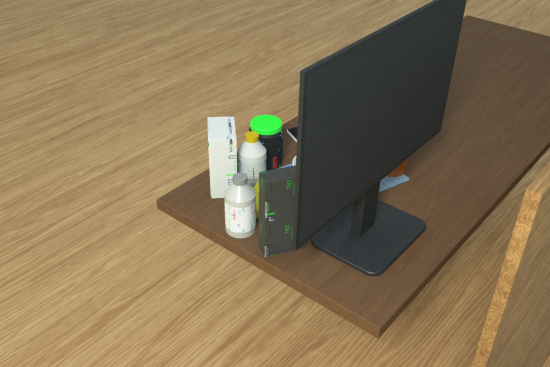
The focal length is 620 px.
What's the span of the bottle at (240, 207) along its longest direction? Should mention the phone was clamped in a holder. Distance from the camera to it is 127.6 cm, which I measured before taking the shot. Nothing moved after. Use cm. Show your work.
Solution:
Depth ≈ 127.6 cm, as given
Edge pixels: (240, 172), (240, 238)
Span in pixels = 238 - 172 = 66 px
Real span = depth * span in pixels / focal length = 127.6 * 66 / 620 = 13.6 cm
